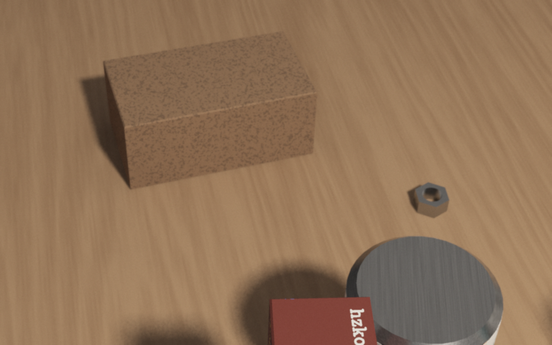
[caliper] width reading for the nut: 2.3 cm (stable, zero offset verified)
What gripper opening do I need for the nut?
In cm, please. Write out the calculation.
Physical span ≈ 2.3 cm (given)
So the width is 2.3 cm.
